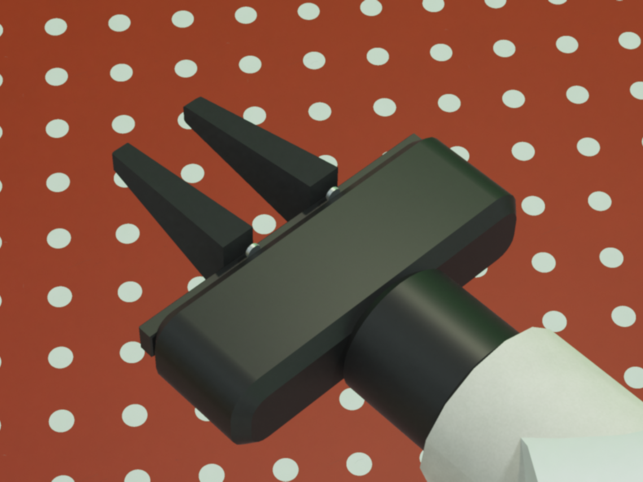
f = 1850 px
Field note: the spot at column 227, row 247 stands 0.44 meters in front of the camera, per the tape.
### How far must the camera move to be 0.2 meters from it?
0.24 meters

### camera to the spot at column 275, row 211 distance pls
About 1.193 meters

